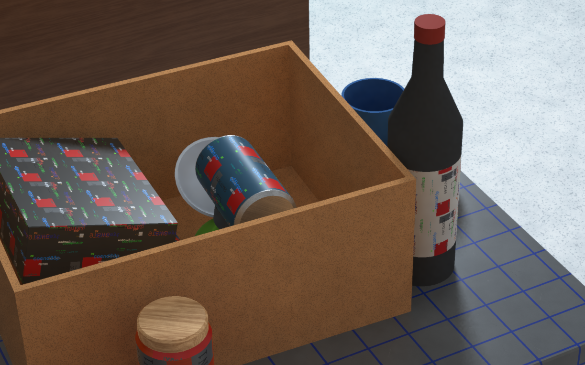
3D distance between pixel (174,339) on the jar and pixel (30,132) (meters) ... 0.38
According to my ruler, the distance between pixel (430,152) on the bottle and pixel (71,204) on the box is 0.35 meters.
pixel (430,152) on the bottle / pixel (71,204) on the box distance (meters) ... 0.35
